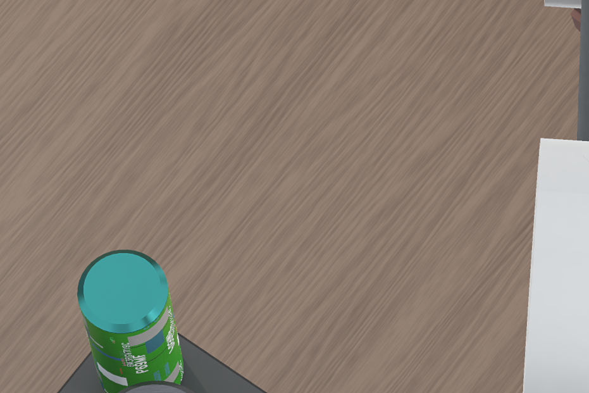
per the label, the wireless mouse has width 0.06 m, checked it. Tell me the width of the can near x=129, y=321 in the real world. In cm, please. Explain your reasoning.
Distance ≈ 175.5 cm
Edges: (85, 329), (173, 312)
Span in pixels = sqrt((173 - 85)^2 + (329 - 312)^2) = 90 px
Focal length ≈ 3000 px
Actual span = distance * span in pixels / focal length = 175.5 * 90 / 3000 = 5.3 cm
